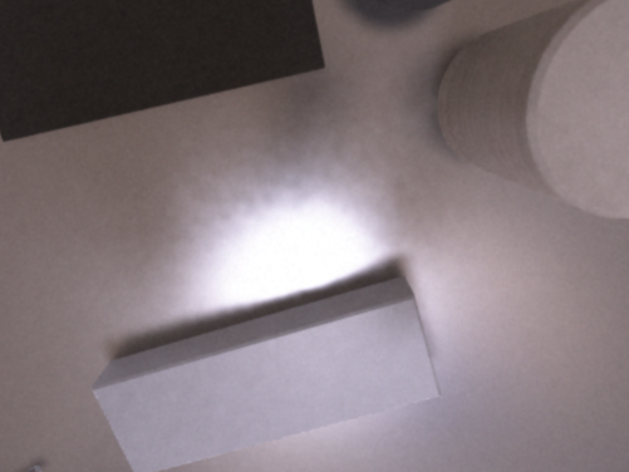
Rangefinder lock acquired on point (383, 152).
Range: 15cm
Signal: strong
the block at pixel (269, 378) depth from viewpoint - 15cm
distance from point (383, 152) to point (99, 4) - 9cm
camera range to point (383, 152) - 15cm
